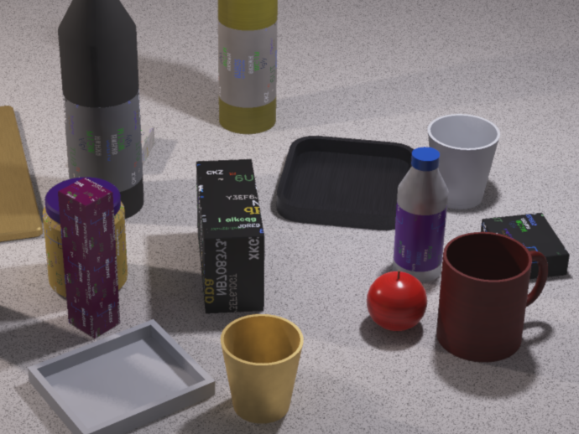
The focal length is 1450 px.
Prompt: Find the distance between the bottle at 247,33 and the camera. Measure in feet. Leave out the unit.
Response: 6

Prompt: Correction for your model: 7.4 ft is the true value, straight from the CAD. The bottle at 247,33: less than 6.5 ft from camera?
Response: no

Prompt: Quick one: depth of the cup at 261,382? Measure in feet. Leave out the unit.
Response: 5.6

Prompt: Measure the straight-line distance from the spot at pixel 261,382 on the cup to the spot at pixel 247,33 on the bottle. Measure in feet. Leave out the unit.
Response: 2.4

